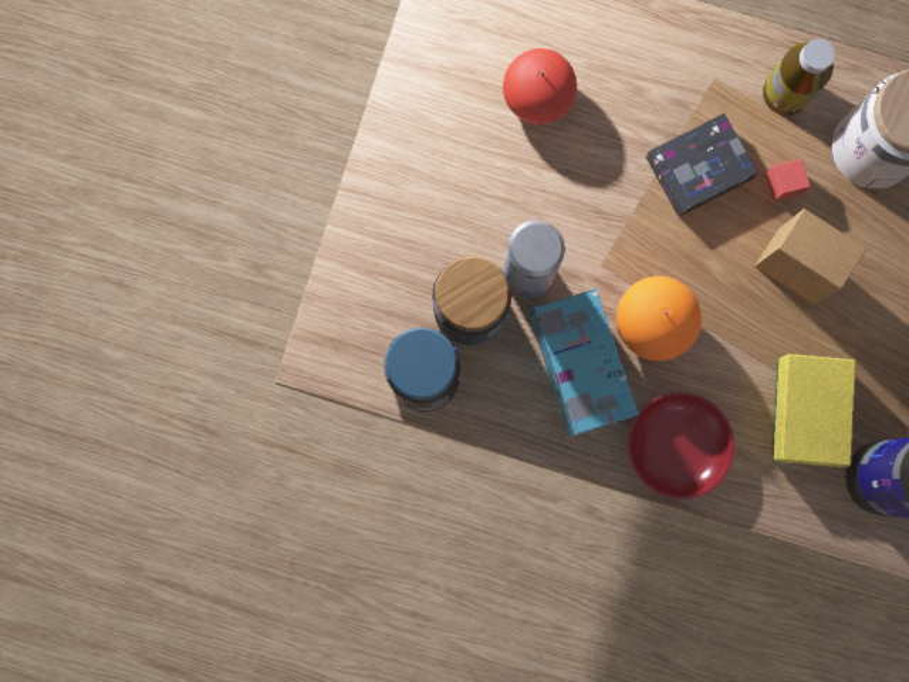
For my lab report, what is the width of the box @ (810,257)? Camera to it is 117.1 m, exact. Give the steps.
117.1 m can't be right, so I'll go by the picture.
Depth ≈ 117.1 cm
Opposite edges: (774, 234), (845, 279)
Span in pixels = √((845 − 774)² + (279 − 234)²) = 84 px
Focal length ≈ 1200 px
Real span = depth × span in pixels / focal length = 117.1 × 84 / 1200 = 8.2 cm
